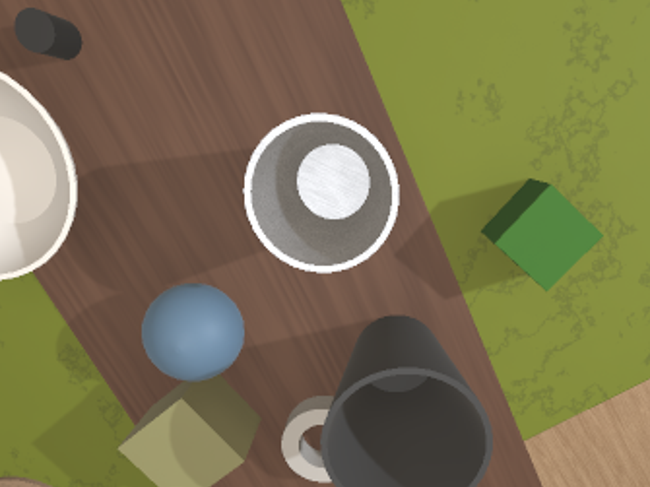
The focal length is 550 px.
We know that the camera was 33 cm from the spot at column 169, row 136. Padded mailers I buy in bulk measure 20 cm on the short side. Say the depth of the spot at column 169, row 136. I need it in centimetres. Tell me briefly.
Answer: 33 cm.
